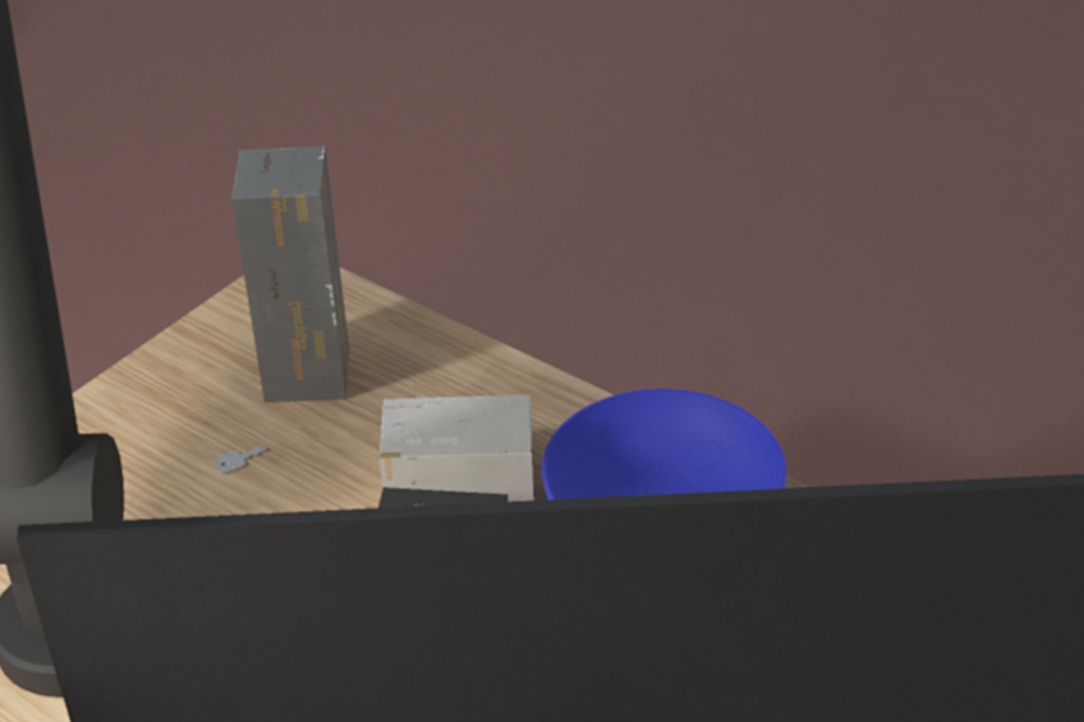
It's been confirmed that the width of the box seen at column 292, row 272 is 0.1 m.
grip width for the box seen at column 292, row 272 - 0.1 m.
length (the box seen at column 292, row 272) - 0.29 m.
